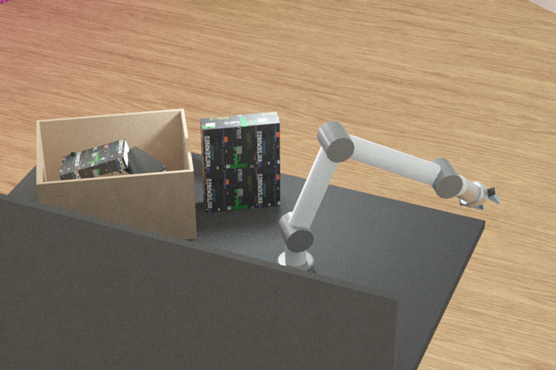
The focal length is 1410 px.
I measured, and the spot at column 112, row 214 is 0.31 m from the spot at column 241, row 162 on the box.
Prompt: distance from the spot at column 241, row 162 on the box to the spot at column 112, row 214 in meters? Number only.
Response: 0.31

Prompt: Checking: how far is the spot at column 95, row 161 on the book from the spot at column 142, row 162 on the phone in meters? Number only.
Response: 0.1

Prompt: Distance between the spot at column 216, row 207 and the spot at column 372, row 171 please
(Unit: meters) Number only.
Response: 1.5

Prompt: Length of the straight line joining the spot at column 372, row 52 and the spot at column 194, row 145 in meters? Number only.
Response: 0.88

